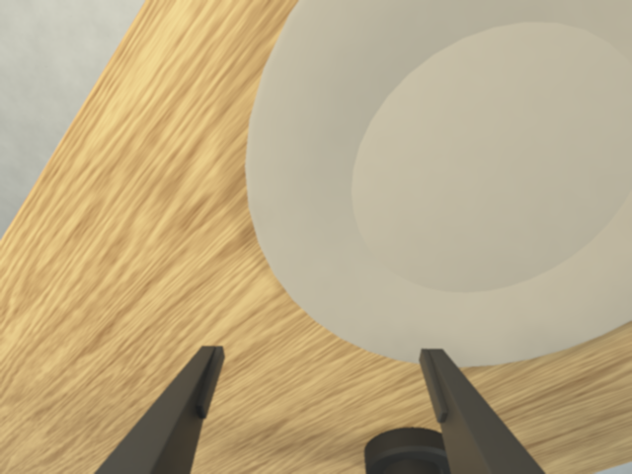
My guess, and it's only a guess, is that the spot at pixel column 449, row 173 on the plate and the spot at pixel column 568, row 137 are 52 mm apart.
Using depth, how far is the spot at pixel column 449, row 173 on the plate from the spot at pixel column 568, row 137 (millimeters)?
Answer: 59 mm
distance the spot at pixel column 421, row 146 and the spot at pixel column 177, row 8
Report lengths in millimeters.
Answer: 134 mm
